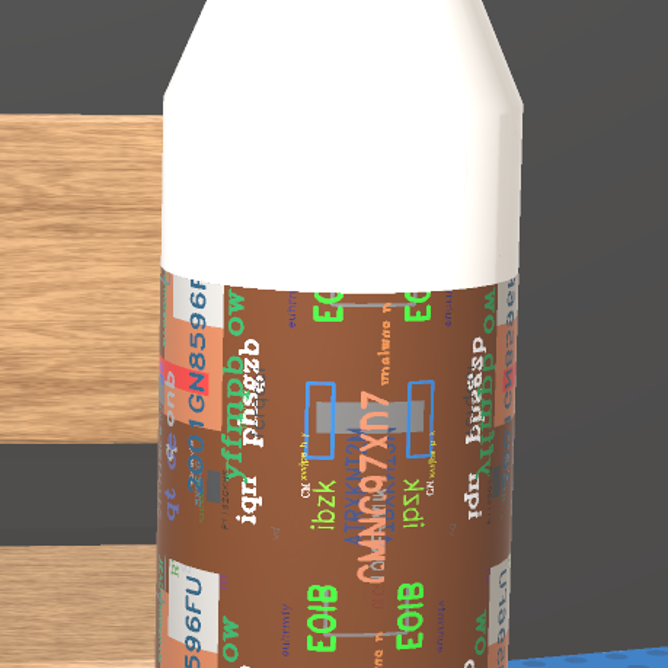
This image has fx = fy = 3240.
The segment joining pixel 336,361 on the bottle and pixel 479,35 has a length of 74 mm.
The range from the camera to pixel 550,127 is 3087 mm.
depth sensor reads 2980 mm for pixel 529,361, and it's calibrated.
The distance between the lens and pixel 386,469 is 629 mm.
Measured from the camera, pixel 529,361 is 2980 mm away.
